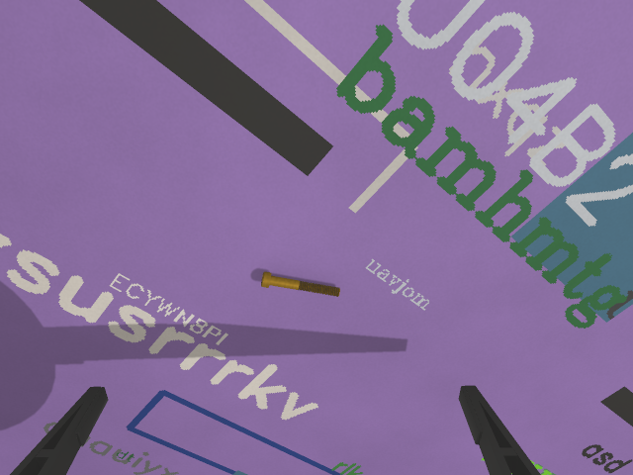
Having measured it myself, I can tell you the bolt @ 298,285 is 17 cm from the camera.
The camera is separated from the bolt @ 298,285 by 17 cm.
